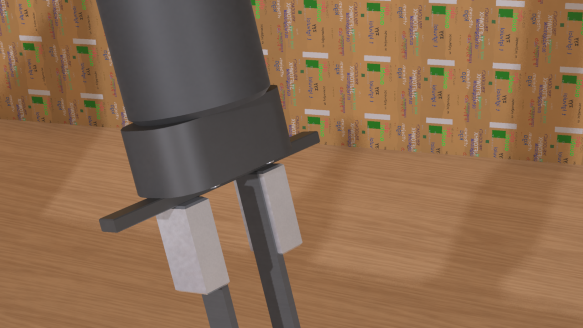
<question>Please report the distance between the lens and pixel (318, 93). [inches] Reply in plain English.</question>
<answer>Along the camera's viewing axis, pixel (318, 93) is 111.6 inches out.</answer>
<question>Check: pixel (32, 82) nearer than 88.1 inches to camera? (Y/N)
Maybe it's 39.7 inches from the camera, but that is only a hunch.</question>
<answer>N</answer>
